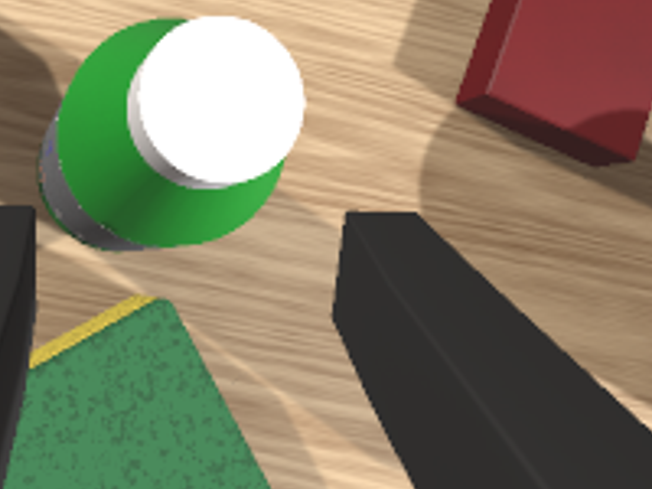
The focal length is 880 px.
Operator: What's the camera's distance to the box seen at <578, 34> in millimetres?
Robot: 305
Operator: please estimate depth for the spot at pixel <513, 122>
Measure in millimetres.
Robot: 310
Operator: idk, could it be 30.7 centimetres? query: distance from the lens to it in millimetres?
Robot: 310
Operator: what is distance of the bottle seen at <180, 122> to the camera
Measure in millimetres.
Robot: 152
